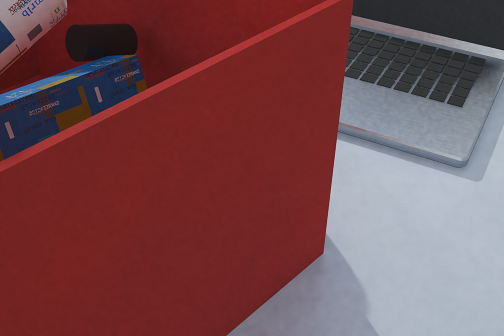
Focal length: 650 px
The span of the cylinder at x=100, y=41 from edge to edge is 26 millimeters.
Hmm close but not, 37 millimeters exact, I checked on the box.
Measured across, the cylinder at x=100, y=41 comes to 37 millimeters.
